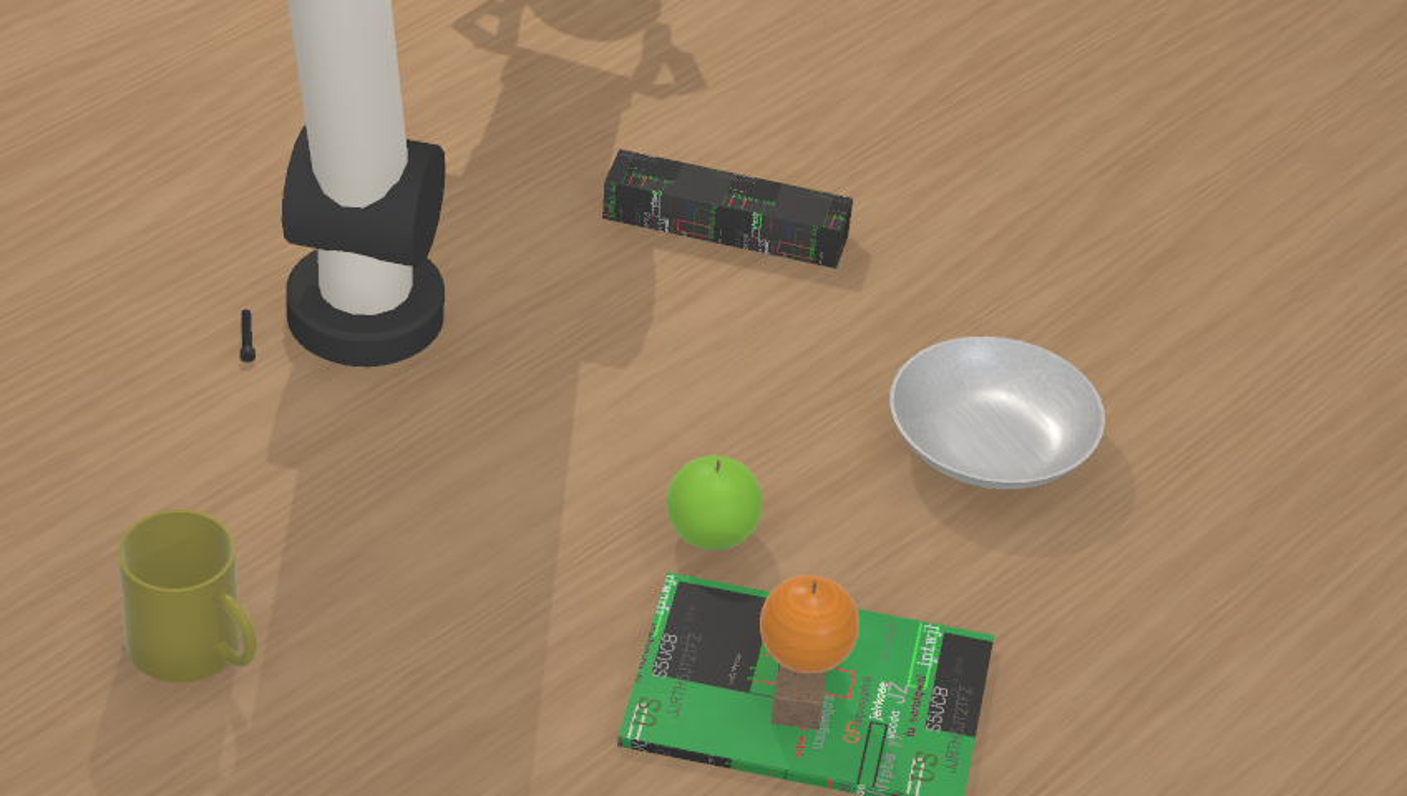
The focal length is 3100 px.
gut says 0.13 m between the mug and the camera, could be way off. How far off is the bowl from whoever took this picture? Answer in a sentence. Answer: That's 2.45 m.
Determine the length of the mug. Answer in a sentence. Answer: I'd put the mug at 0.12 m.
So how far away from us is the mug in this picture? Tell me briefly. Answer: 2.14 m from the camera.
